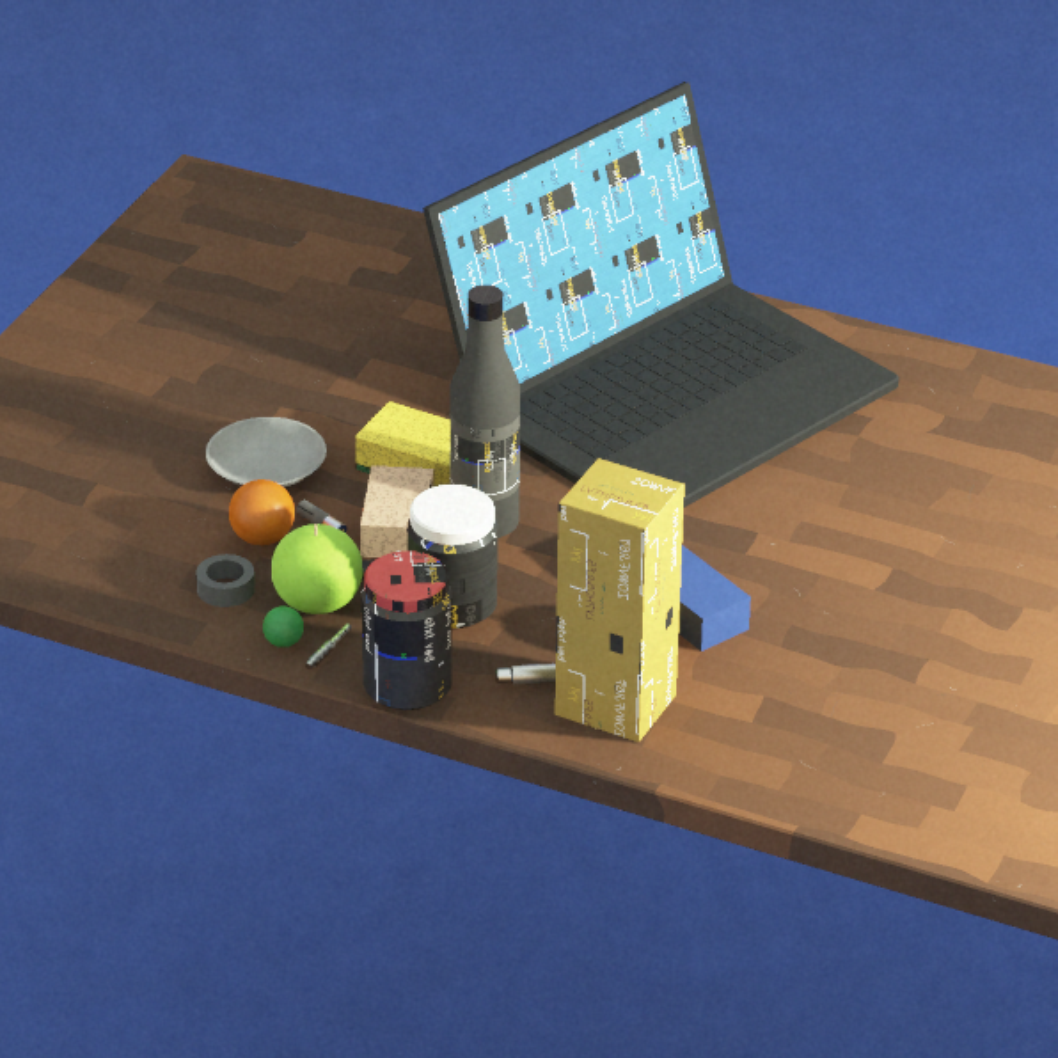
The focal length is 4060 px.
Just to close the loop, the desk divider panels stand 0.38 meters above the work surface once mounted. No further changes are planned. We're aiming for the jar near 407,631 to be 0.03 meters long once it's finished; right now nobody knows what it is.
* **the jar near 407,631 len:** 0.13 meters
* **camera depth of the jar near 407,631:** 3.25 meters
